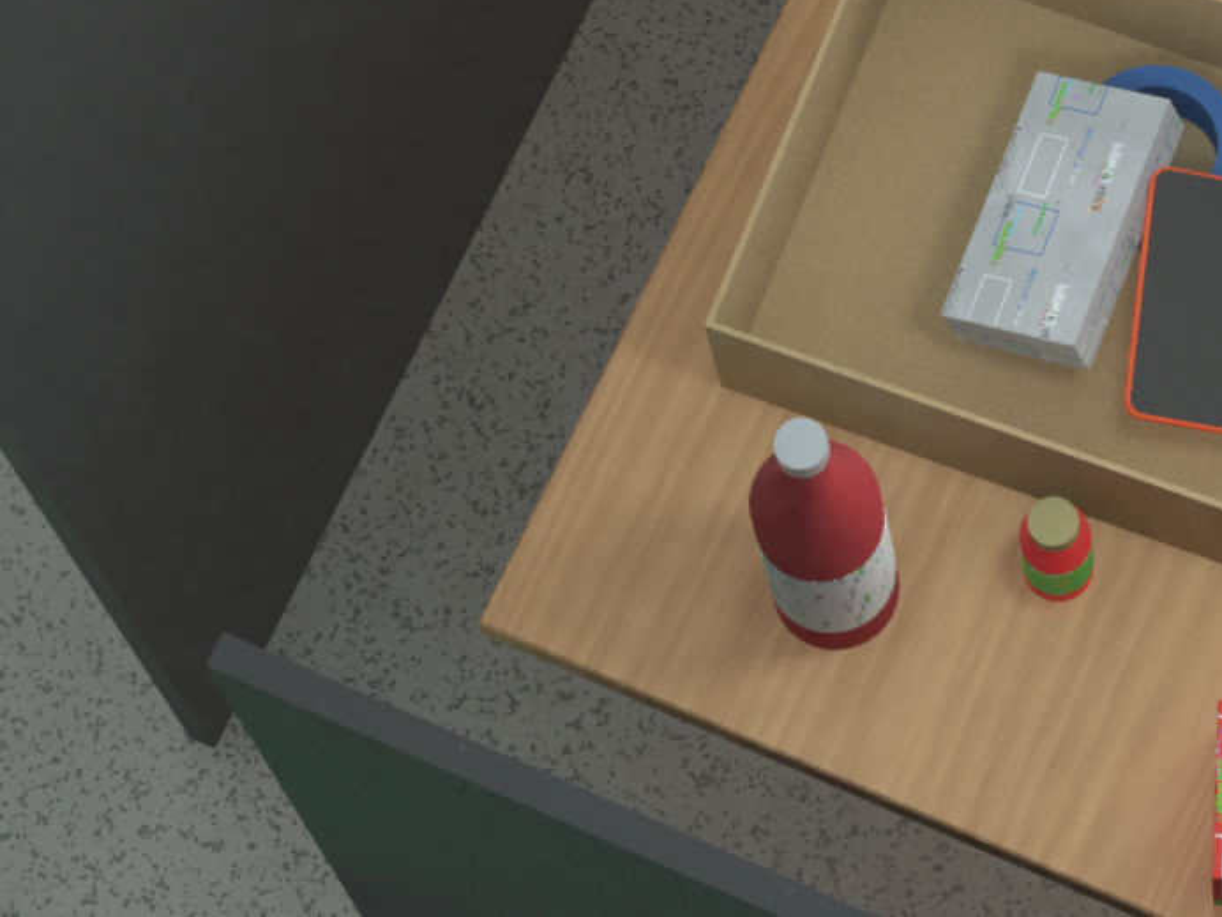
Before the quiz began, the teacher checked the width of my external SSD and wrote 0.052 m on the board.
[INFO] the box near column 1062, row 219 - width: 0.1 m
